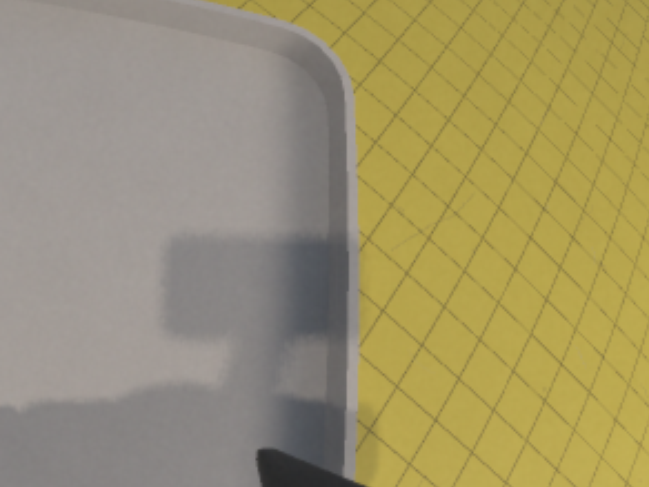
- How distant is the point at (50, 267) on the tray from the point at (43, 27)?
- ~9.7 cm.
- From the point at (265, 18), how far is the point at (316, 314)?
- ~11.5 cm.
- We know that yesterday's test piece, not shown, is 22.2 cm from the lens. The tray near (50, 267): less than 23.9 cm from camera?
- Yes.
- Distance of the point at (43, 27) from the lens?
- ~23.8 cm.
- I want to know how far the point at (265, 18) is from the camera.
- ~26.1 cm.
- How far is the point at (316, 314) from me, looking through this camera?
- ~23.9 cm.
